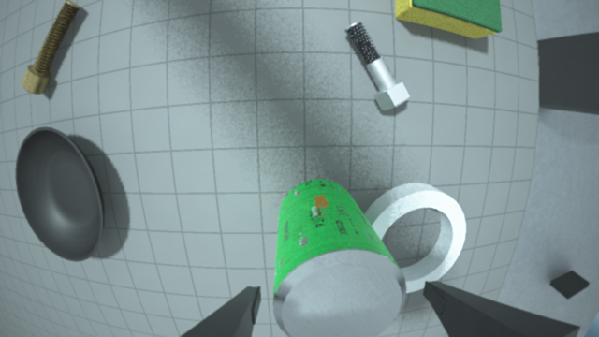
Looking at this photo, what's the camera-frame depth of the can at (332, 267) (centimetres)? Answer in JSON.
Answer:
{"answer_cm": 11}
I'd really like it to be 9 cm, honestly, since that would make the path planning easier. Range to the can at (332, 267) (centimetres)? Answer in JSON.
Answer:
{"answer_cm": 11}
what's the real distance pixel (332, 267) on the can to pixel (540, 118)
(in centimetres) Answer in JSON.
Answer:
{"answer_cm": 178}
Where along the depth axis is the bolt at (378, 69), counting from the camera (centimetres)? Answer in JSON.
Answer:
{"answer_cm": 19}
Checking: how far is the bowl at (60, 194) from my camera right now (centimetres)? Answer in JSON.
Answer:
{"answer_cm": 21}
